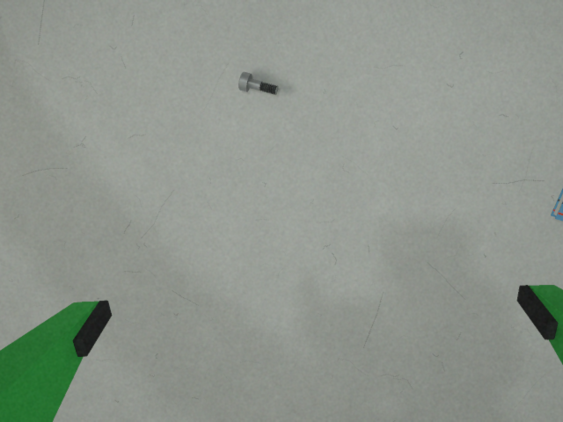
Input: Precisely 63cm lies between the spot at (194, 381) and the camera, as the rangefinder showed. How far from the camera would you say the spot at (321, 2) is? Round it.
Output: 48cm
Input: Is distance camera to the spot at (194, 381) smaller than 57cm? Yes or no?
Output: no
